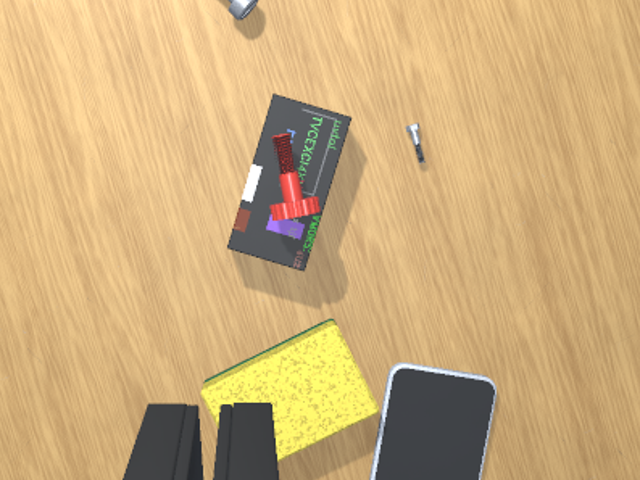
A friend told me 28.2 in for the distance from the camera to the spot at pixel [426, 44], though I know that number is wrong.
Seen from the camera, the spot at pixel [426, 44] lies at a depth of 16.7 in.
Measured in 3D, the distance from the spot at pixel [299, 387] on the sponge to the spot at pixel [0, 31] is 11.8 in.
